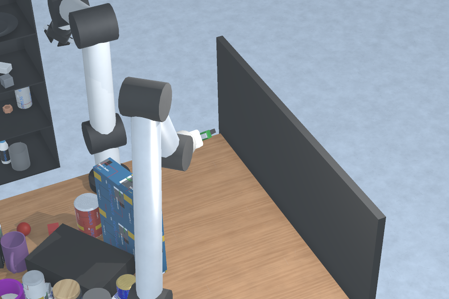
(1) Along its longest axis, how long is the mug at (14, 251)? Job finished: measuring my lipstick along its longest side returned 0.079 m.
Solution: about 0.11 m
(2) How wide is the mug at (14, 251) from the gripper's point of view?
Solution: about 0.06 m
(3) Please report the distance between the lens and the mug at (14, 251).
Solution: about 2.45 m
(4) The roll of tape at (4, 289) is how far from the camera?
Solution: about 2.43 m
